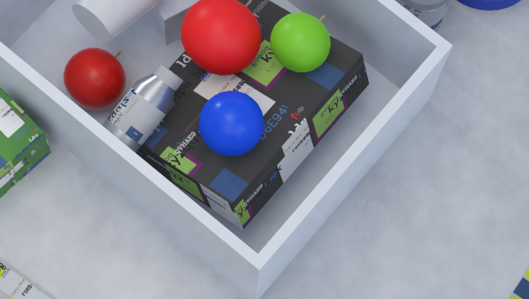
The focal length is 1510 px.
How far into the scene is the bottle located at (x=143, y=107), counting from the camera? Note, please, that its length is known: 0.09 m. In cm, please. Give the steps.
Actual span ≈ 9.0 cm (given)
Edge pixels: (118, 138), (171, 71)
Apparent span = √((171 − 118)² + (138 − 71)²) = 85 px
Depth = focal length × actual span / apparent span = 1510 × 9.0 / 85 = 159.9 cm
